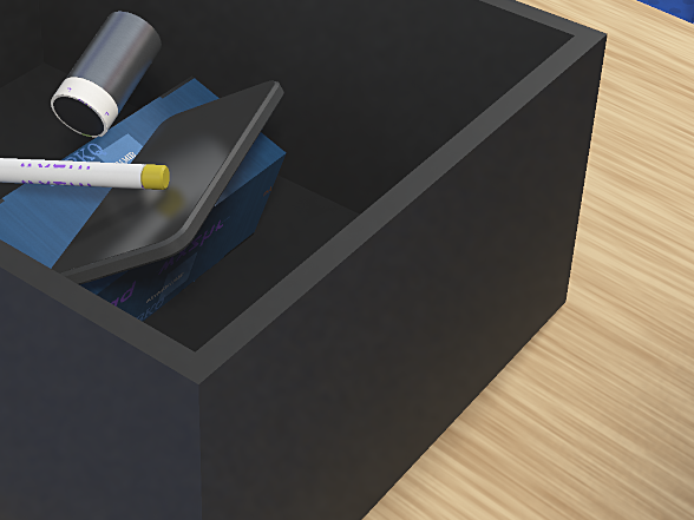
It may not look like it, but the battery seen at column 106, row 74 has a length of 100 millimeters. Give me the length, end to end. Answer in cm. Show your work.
Physical size = 10.0 cm (as stated)
There's nothing to calculate: the length is 10.0 cm.
